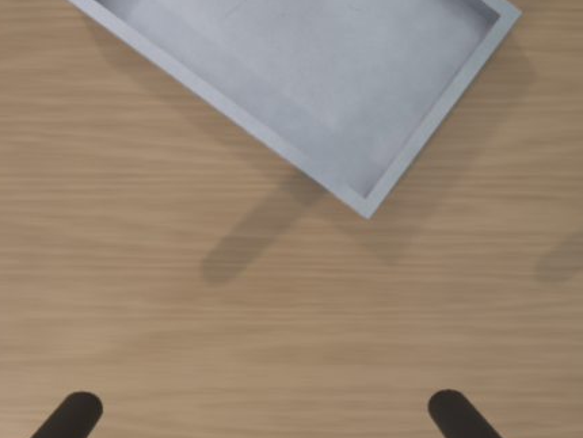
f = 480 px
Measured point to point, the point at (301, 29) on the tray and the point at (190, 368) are 12 centimetres apart.
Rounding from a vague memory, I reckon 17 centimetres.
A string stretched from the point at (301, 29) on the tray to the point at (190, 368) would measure 12 centimetres.
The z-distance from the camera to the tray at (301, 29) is 16 centimetres.
